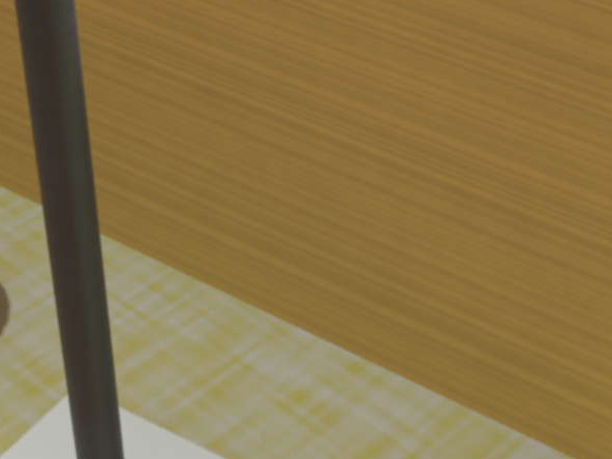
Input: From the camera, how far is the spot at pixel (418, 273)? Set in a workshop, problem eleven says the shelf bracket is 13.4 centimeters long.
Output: 55.4 centimeters.
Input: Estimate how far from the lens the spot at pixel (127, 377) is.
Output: 58.9 centimeters.
